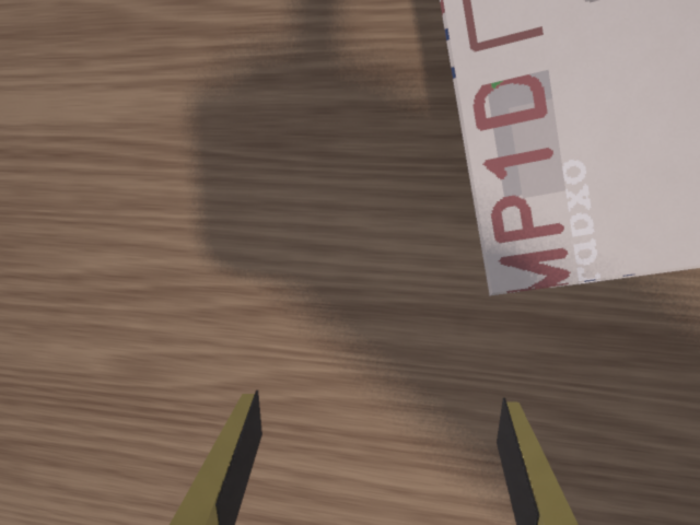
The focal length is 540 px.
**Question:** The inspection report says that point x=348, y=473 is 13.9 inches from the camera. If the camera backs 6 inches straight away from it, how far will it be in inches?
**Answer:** 19.9 inches

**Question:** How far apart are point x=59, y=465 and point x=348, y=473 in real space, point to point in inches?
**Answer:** approx. 9 inches

